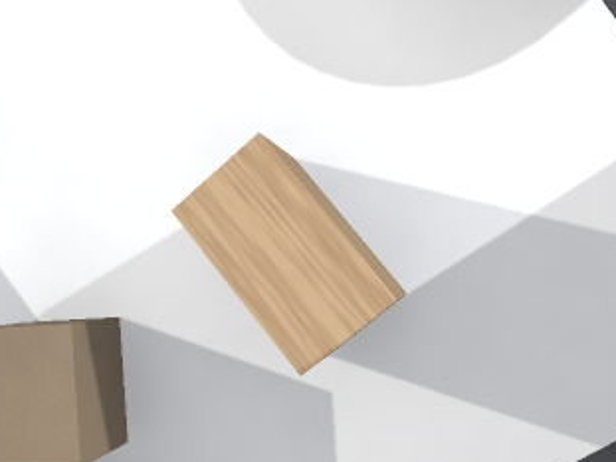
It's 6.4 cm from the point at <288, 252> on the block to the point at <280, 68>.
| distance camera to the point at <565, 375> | 19 cm |
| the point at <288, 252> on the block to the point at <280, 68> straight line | 6.4 cm |
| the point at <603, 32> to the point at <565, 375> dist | 8.1 cm |
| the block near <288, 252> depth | 16.2 cm |
